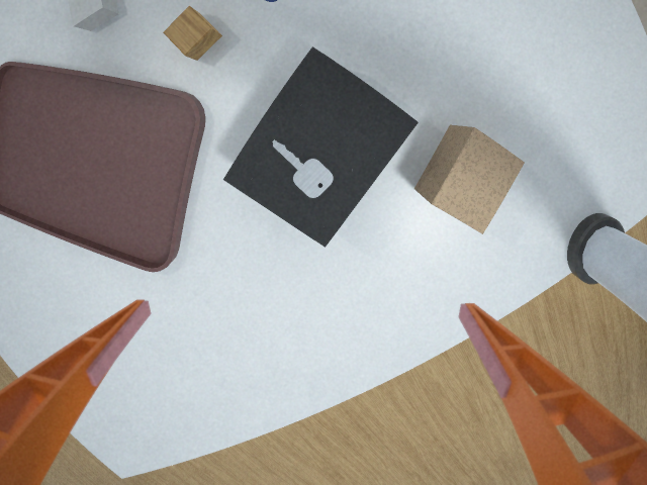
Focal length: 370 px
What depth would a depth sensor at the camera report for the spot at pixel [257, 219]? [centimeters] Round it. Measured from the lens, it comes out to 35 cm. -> 35 cm
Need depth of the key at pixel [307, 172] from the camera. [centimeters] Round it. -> 27 cm
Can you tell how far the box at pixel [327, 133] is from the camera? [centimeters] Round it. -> 26 cm
